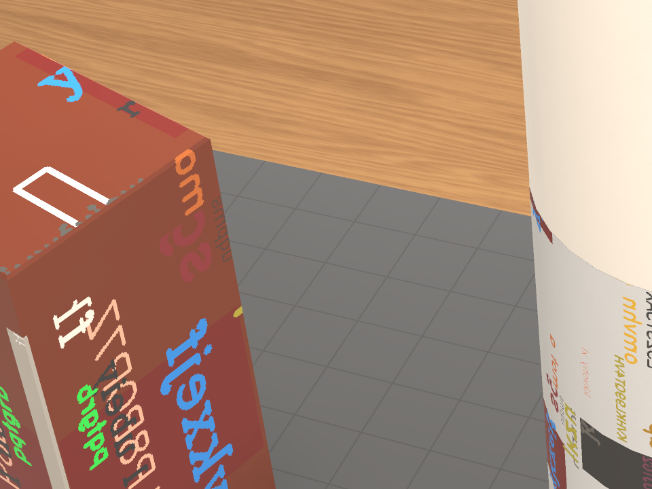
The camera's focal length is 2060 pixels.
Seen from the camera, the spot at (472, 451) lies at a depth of 23.2 inches.
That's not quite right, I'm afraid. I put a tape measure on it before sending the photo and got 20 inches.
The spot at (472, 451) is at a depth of 20 inches.
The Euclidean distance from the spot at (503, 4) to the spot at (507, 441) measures 46.4 inches.
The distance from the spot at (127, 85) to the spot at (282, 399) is 44.2 inches.
